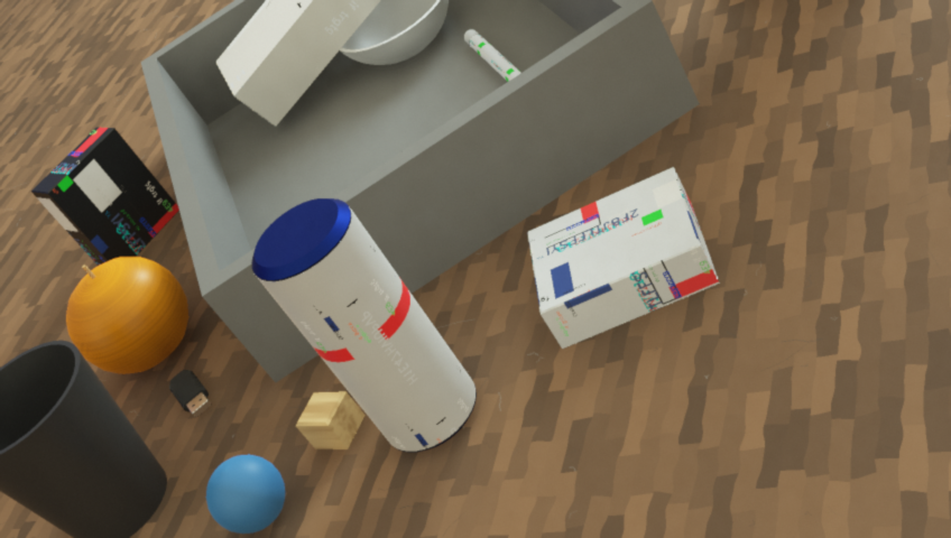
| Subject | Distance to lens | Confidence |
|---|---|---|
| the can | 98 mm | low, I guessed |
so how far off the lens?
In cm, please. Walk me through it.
True span ≈ 5.1 cm
Edge pixels: (323, 360), (408, 292)
Apparent span = √((408 - 323)² + (360 - 292)²) = 109 px
Focal length ≈ 1230 px
Depth = focal length × true span / apparent span = 1230 × 5.1 / 109 = 57.6 cm
